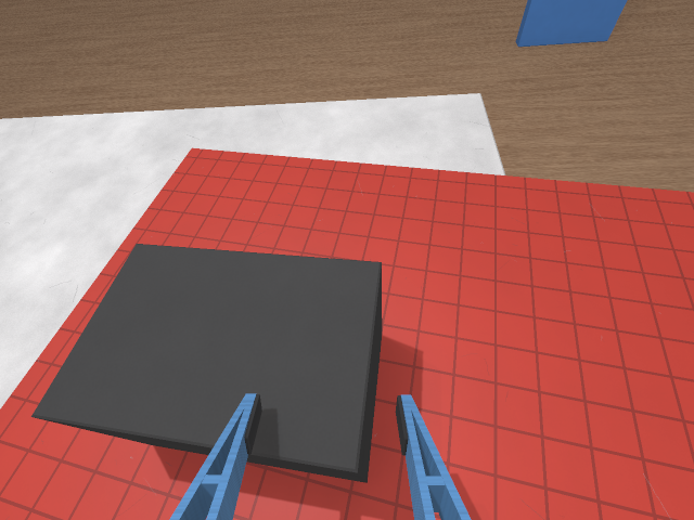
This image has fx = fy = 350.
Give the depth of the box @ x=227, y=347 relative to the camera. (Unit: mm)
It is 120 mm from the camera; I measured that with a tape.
120 mm
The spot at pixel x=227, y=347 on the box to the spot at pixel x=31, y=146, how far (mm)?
around 370 mm
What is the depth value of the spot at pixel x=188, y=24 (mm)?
around 2043 mm
